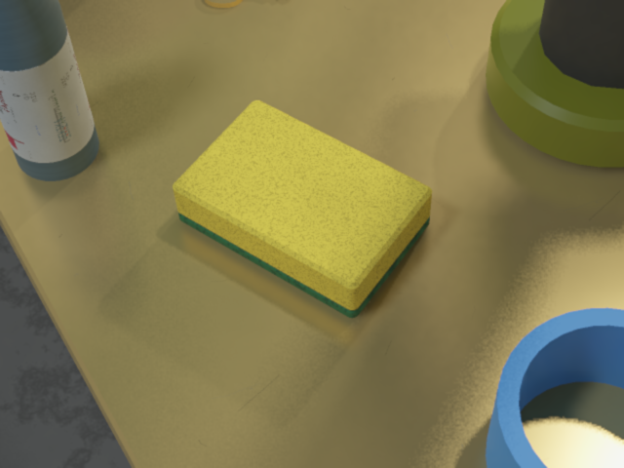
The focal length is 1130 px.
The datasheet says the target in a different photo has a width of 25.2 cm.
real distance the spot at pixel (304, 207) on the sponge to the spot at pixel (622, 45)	16.7 cm.
